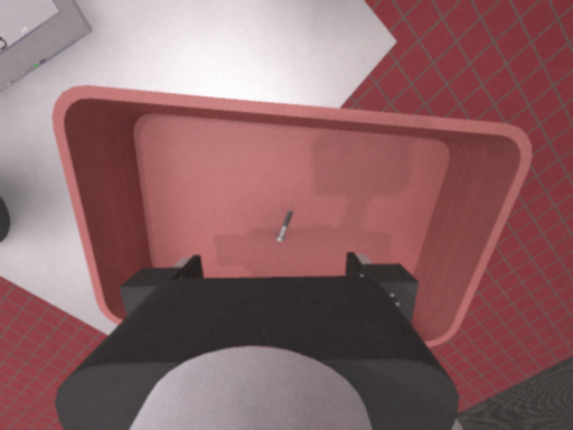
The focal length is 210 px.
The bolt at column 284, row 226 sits 19.6 cm from the camera.
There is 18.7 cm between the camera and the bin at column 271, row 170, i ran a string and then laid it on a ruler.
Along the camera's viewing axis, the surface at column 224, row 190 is 19.3 cm out.
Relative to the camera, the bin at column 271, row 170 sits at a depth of 18.7 cm.
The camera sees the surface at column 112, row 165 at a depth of 15.8 cm.
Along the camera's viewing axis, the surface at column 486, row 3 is 15.3 cm out.
